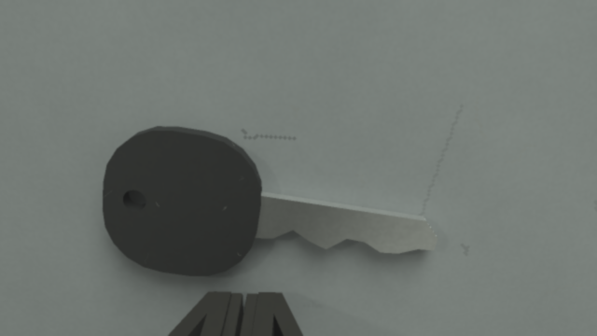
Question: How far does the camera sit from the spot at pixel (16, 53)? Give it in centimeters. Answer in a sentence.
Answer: The camera sees the spot at pixel (16, 53) at a depth of 7.4 centimetres.

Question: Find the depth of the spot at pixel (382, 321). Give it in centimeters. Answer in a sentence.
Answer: The spot at pixel (382, 321) has a depth from the camera of 9.2 centimetres.

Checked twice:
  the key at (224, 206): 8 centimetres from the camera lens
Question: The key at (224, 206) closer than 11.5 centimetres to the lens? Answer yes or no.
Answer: yes

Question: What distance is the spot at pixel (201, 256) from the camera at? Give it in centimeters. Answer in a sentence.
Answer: Measured from the camera, the spot at pixel (201, 256) is 8.3 centimetres away.

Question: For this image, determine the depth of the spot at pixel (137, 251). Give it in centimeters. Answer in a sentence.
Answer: Along the camera's viewing axis, the spot at pixel (137, 251) is 8.3 centimetres out.

